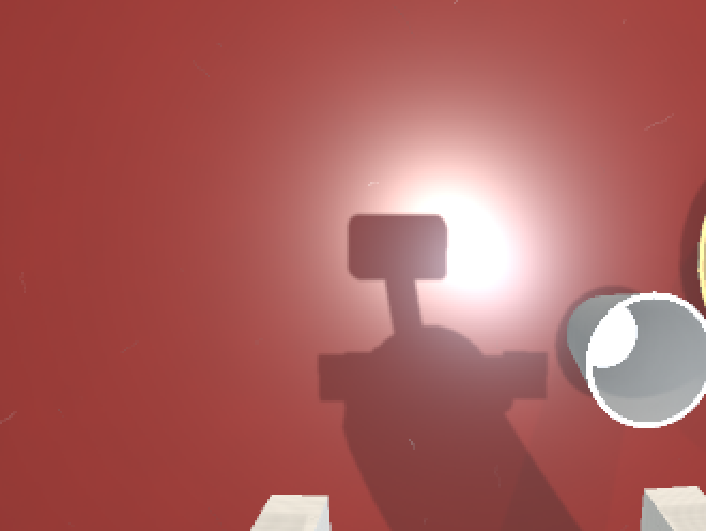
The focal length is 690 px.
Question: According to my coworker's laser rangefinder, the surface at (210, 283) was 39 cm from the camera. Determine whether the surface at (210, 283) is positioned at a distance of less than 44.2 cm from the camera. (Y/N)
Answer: Y

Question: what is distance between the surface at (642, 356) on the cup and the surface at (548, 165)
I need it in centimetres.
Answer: 11.8 cm

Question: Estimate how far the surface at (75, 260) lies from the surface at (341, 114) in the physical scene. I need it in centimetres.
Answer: 18.2 cm

